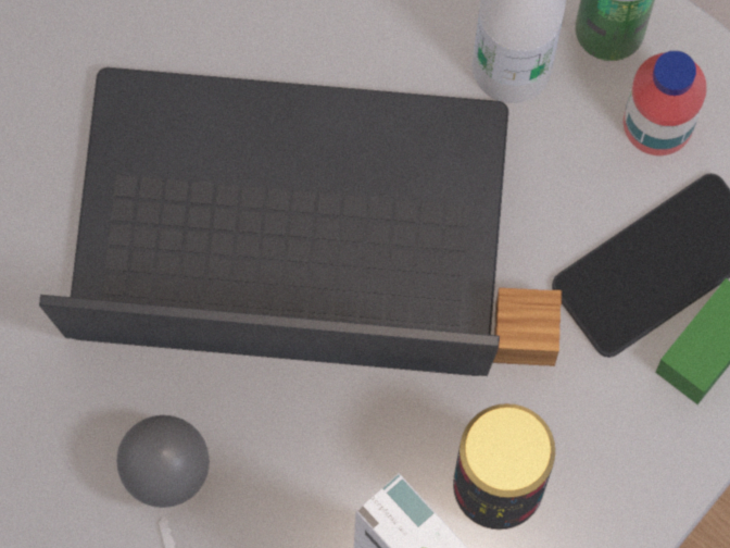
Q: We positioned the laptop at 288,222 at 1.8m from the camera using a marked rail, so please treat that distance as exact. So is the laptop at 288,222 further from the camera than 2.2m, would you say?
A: no
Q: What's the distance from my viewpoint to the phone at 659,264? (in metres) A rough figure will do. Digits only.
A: 1.8
